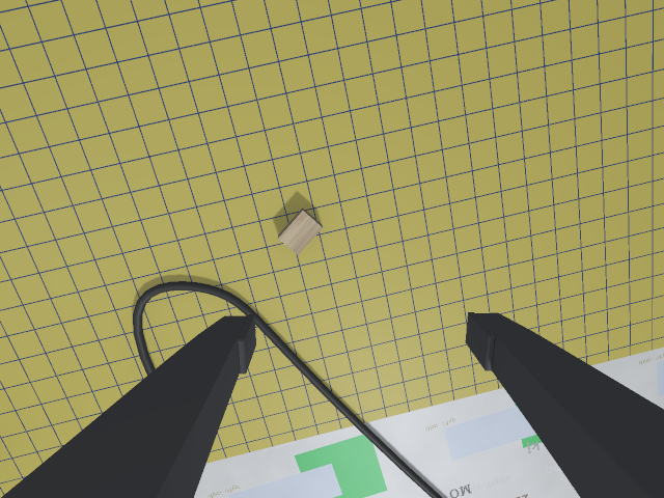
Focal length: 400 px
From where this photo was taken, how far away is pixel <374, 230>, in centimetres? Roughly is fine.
Somewhere near 30 cm.
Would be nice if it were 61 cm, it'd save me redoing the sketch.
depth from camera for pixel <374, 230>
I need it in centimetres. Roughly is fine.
The camera is 30 cm from pixel <374, 230>.
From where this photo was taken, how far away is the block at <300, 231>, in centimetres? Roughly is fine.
Roughly 28 cm from the viewpoint.
